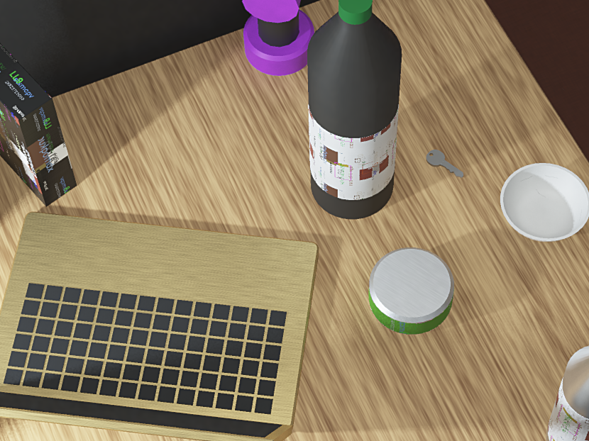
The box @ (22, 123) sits 147 centimetres from the camera.
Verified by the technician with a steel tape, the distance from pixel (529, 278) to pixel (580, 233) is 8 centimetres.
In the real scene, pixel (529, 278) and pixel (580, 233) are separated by 8 centimetres, point to point.
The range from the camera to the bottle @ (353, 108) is 146 centimetres.
